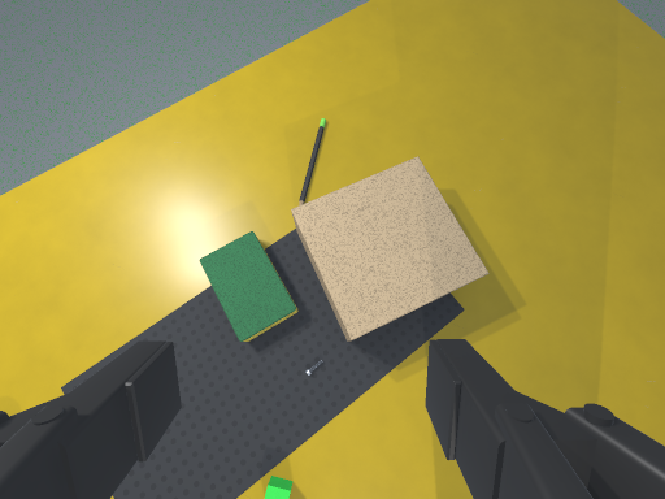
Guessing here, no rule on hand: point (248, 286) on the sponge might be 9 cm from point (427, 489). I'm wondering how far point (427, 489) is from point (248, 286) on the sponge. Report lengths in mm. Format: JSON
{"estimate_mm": 282}
